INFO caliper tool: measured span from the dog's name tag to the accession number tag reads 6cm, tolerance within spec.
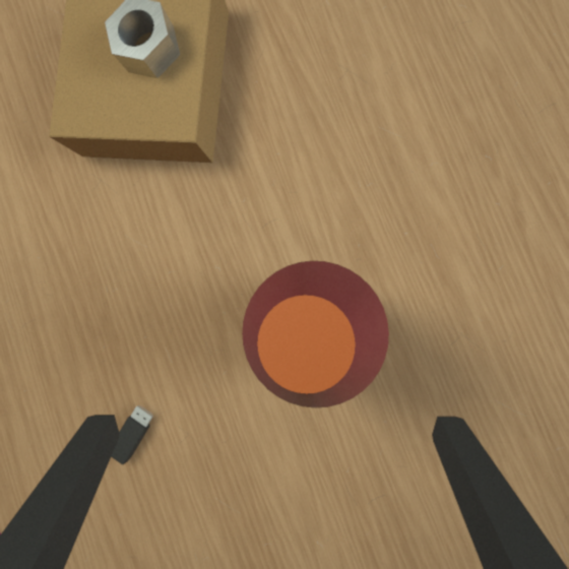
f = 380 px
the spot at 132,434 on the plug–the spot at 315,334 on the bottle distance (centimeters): 22
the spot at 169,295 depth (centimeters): 29
